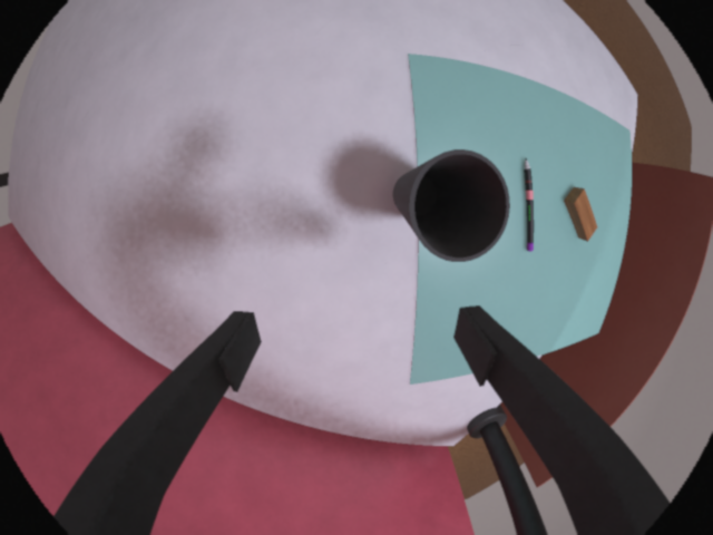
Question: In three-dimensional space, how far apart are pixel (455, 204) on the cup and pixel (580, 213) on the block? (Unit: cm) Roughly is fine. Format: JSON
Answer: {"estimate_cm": 22}

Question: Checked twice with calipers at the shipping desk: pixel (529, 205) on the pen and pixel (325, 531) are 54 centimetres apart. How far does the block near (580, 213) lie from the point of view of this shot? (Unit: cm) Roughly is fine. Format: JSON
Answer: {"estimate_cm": 23}

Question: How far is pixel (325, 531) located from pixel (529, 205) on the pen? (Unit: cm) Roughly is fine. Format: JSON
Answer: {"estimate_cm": 54}

